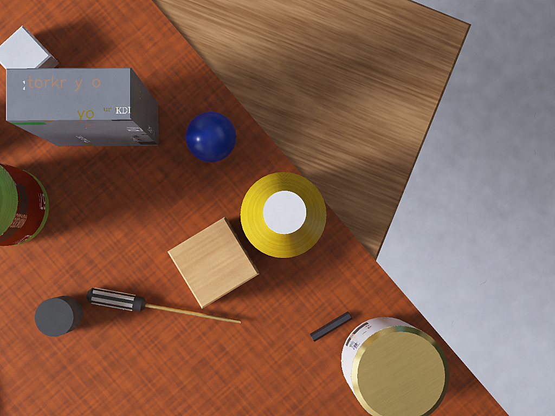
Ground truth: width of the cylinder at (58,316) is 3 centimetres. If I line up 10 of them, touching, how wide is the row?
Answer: 30 centimetres
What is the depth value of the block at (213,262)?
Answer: Approx. 81.2 centimetres
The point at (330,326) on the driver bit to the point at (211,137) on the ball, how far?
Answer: Approx. 19 centimetres
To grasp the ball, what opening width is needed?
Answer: Approx. 4.1 centimetres
